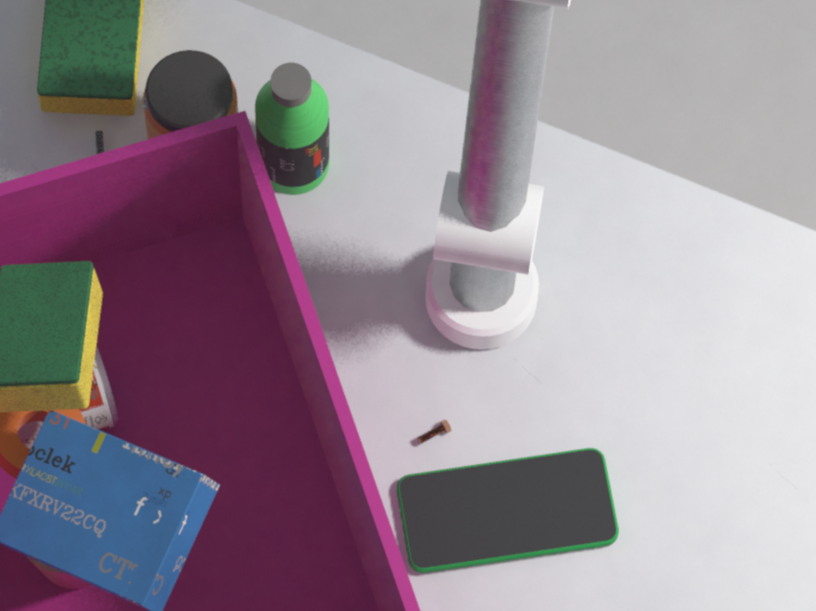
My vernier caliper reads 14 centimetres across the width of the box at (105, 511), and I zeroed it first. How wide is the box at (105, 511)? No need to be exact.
14 centimetres

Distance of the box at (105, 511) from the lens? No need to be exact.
around 251 centimetres

